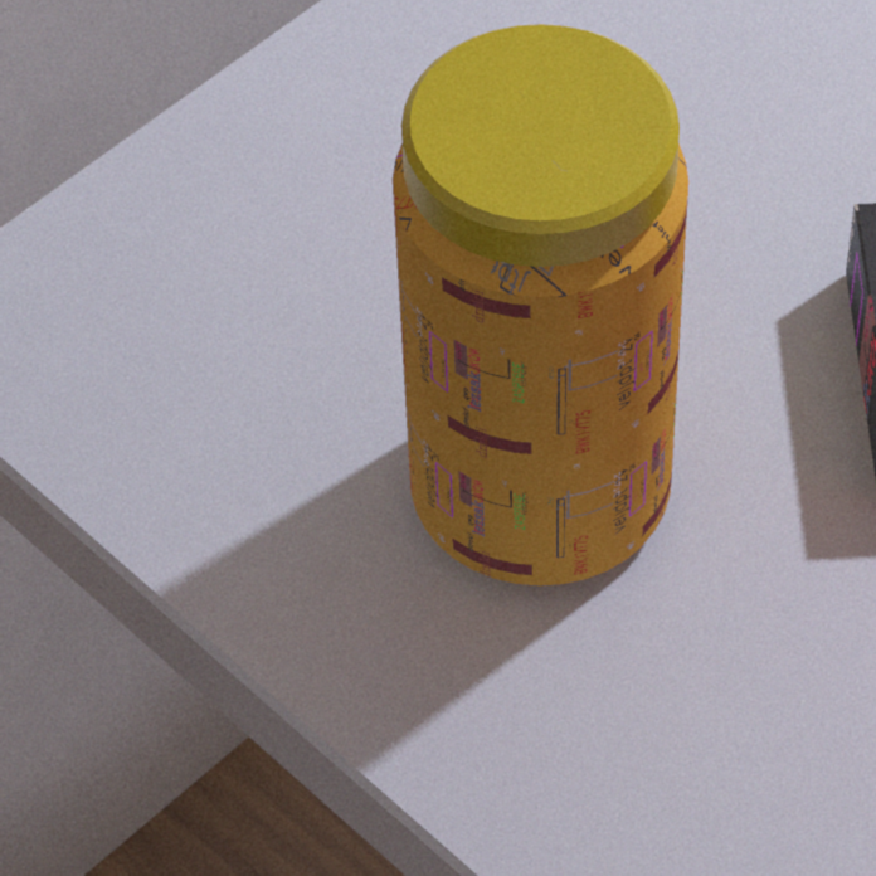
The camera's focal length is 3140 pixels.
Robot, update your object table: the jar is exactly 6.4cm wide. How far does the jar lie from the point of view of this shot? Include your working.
Actual size ≈ 6.4 cm (as stated)
Edge pixels: (399, 304), (681, 304)
Size in pixels = 681 - 399 = 282 px
Depth = focal length * actual size / size in pixels = 3140 * 6.4 / 282 = 71.3 cm
